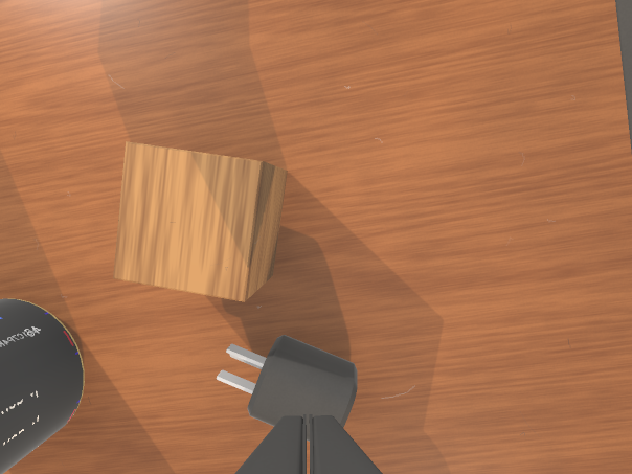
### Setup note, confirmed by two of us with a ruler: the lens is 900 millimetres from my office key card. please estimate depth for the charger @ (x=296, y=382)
156 millimetres.

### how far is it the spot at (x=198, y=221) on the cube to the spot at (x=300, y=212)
56 millimetres.

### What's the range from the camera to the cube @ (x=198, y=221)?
137 millimetres.

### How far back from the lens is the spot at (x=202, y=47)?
179 millimetres.

